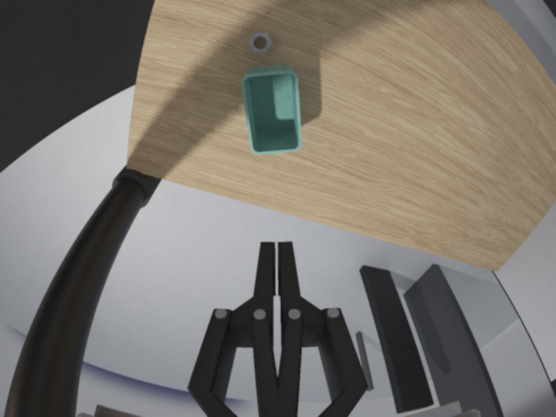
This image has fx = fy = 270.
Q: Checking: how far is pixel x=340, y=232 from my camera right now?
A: 57.7 inches
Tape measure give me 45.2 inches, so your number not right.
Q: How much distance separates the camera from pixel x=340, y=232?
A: 45.2 inches
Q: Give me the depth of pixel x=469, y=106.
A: 13 inches
